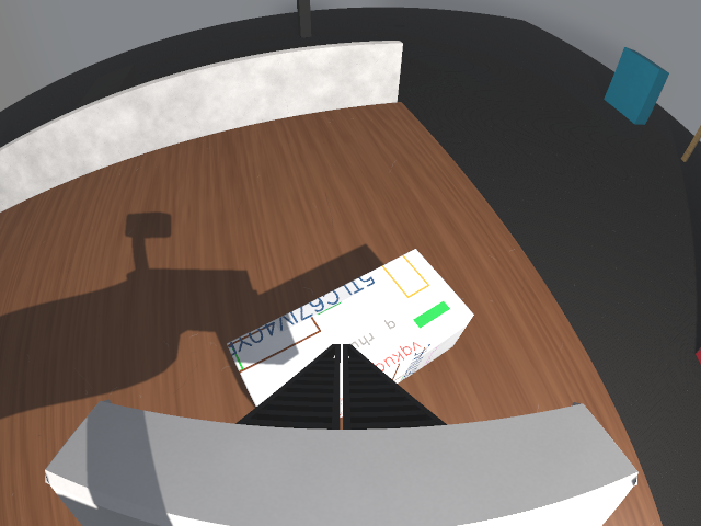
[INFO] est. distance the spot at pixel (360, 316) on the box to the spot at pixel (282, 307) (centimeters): 11.6
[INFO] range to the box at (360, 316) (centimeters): 27.4
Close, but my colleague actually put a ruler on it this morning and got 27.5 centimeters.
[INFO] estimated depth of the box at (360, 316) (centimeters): 27.5
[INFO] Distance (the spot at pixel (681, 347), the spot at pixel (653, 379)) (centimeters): 28.5
